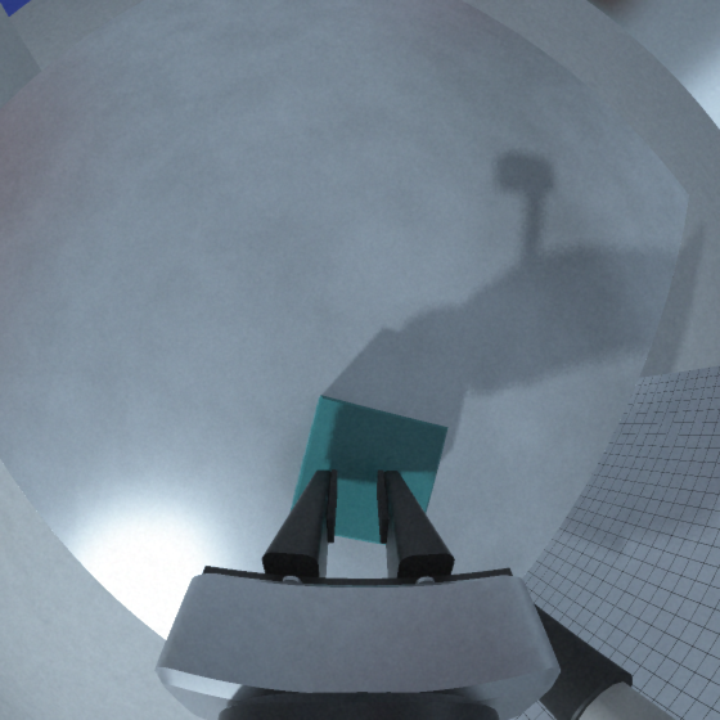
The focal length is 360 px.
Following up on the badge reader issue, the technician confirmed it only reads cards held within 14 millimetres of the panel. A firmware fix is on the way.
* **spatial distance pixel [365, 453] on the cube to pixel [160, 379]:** 140 millimetres
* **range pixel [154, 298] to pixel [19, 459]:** 168 millimetres
